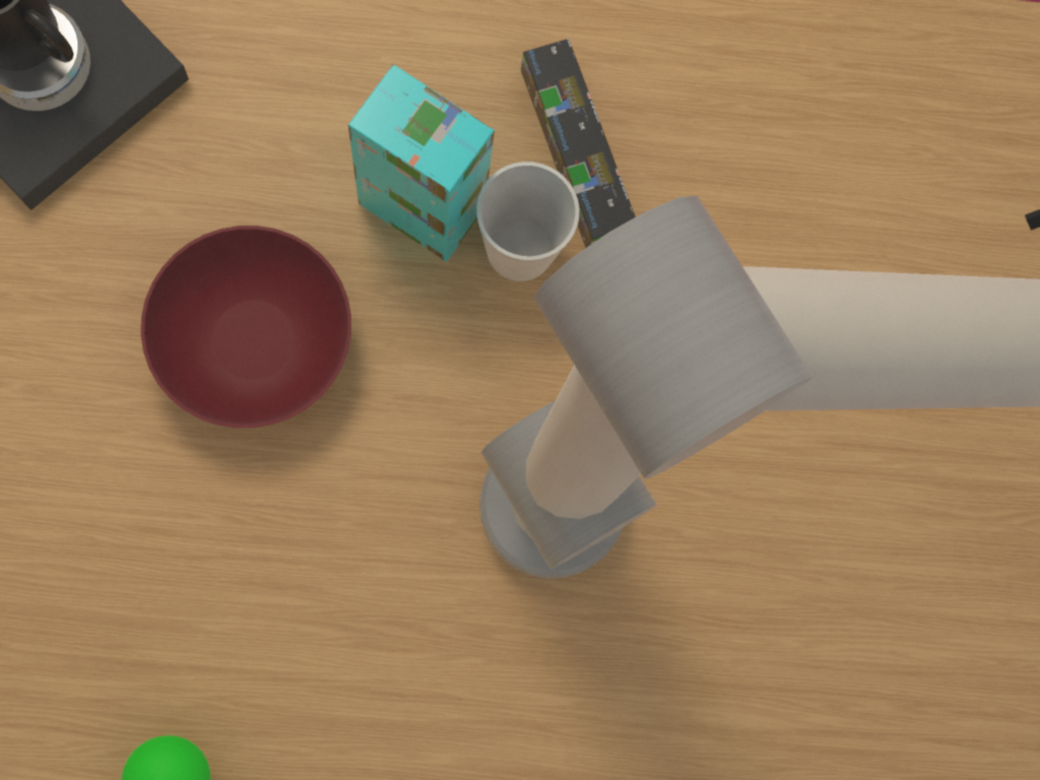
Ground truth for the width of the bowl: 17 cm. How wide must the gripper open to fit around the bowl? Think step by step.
Physical size = 17.0 cm (your figure)
So the width is 17.0 cm.
